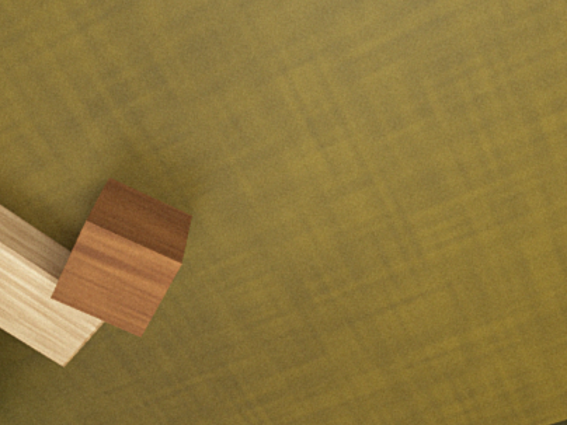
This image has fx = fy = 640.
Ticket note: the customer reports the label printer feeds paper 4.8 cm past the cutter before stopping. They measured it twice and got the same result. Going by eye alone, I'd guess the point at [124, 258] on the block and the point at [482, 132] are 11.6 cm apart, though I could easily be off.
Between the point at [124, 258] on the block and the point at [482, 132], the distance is 14.2 cm.
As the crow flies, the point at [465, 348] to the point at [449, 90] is 12 cm.
